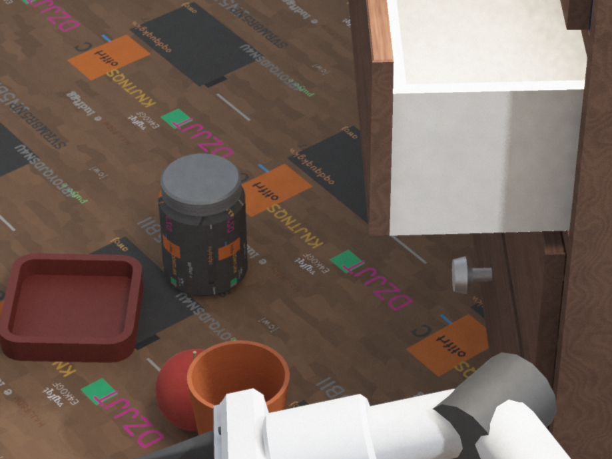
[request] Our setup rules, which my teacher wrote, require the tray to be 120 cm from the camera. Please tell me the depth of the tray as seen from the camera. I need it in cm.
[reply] 160
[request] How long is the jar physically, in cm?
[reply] 11
